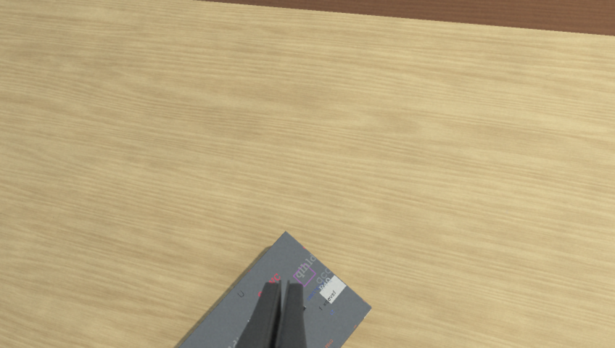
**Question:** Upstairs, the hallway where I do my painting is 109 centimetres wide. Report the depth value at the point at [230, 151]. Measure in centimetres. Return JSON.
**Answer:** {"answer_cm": 41}

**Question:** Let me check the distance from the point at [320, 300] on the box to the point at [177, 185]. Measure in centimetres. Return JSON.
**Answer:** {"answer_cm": 19}

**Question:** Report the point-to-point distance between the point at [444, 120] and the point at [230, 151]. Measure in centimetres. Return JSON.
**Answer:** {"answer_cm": 22}

